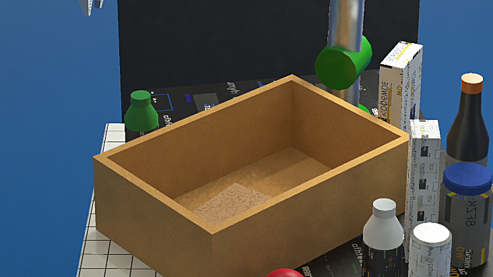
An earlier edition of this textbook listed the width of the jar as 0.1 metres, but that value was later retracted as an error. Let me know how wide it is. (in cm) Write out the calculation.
Distance from the camera ≈ 207.8 cm
Edges: (438, 213), (491, 217)
Size in pixels = √((491 - 438)² + (217 - 213)²) = 53 px
Focal length ≈ 1530 px
Actual size = distance from the camera × size in pixels / focal length = 207.8 × 53 / 1530 = 7.2 cm
